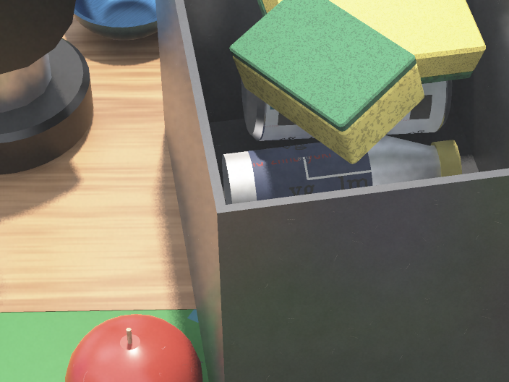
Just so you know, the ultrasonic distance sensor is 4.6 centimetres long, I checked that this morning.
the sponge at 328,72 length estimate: 9.2 centimetres
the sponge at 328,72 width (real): 6.4 centimetres
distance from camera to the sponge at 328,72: 76.5 centimetres
